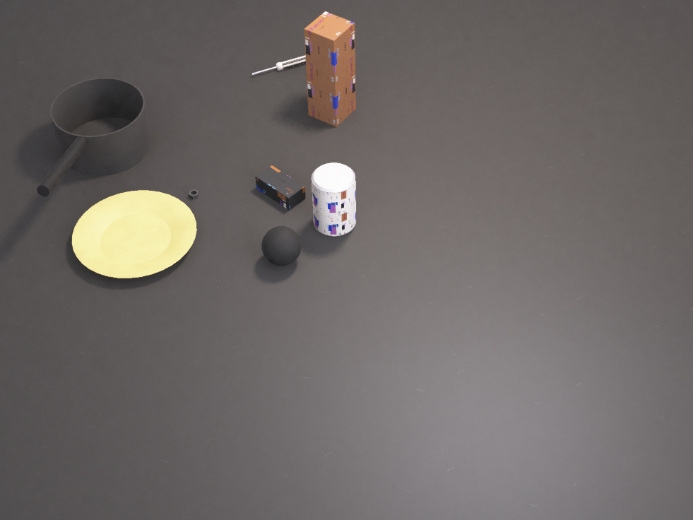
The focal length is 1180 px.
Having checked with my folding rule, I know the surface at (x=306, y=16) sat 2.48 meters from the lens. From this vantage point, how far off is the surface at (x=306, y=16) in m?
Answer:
2.48 meters
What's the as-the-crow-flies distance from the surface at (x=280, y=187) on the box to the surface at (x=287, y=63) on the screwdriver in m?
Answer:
0.38 meters
